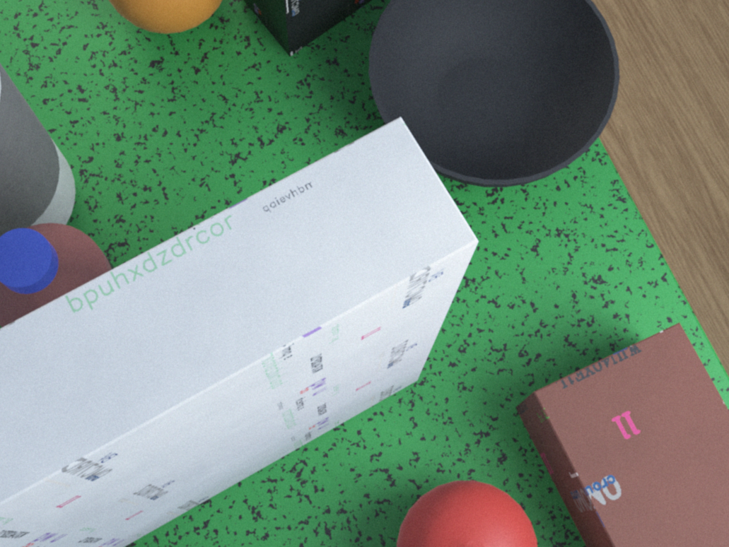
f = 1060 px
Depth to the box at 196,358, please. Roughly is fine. Roughly 35cm
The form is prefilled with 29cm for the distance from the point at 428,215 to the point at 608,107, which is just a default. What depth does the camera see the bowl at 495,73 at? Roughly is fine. Roughly 71cm
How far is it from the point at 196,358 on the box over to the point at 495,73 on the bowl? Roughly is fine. Roughly 41cm
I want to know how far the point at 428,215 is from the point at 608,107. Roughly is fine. Roughly 32cm
